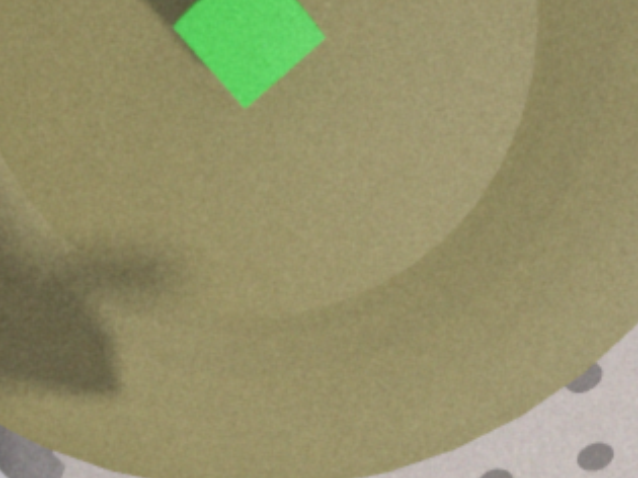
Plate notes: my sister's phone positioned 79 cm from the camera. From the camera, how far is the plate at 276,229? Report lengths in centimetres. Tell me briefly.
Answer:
It's 17.2 cm away.
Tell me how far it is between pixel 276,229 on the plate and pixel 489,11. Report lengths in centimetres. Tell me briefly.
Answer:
Somewhere around 6.6 cm.
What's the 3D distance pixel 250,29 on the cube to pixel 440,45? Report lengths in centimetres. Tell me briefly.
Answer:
I'd say 4.5 cm.
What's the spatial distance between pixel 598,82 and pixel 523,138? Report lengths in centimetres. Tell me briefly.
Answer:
Roughly 1.9 cm.
